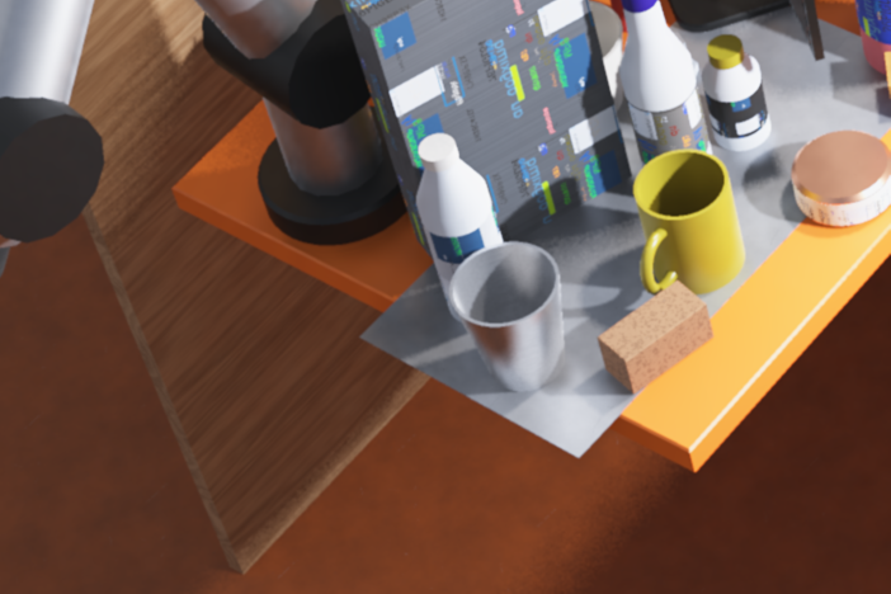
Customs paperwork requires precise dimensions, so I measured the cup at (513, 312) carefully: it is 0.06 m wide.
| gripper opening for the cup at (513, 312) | 0.06 m. |
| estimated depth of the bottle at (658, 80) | 2.11 m. |
